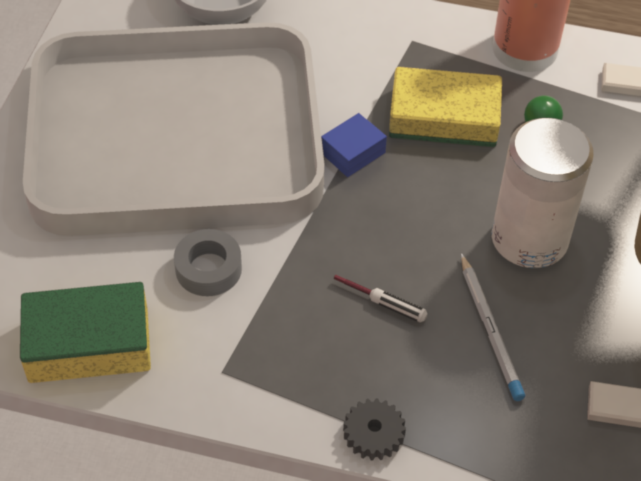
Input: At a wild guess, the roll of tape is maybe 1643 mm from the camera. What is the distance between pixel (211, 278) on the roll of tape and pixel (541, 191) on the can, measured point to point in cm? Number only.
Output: 27.5
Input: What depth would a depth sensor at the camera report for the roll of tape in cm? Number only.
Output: 102.7
